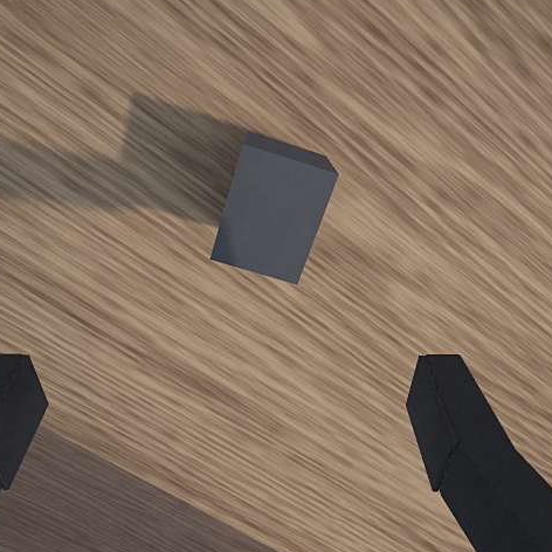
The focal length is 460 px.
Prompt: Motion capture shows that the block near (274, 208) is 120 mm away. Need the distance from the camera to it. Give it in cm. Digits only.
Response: 12

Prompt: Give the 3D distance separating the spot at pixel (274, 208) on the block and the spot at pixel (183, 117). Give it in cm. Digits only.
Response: 4.4

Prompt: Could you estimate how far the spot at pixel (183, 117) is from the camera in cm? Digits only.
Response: 13.8

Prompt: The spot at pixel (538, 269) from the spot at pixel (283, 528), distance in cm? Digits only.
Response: 15

